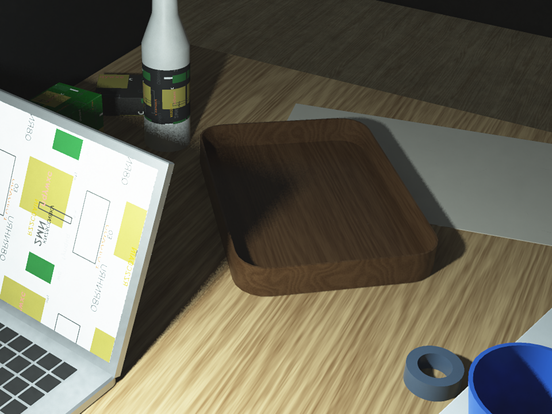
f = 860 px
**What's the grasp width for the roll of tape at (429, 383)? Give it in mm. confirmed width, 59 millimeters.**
59 millimeters

